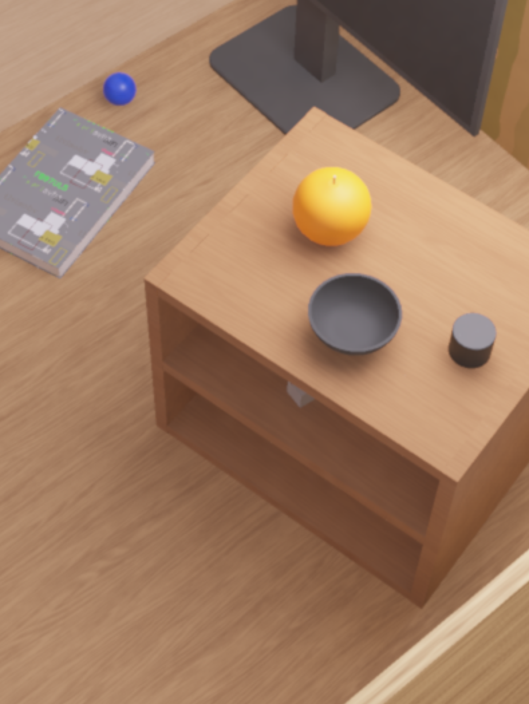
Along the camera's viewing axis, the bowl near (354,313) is 4.4 feet out.
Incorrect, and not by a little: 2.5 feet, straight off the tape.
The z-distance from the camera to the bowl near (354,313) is 2.5 feet.
